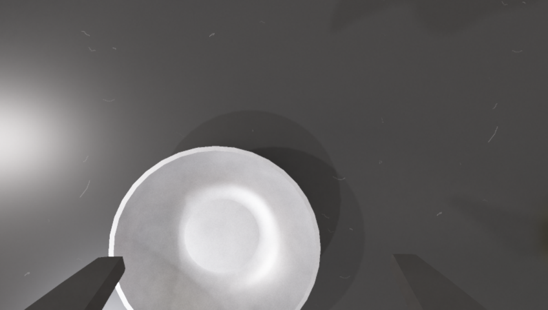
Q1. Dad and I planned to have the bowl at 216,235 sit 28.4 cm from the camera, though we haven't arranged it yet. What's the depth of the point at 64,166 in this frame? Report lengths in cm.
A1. 24.5

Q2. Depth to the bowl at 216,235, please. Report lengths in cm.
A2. 24.9

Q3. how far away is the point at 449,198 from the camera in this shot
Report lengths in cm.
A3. 26.4

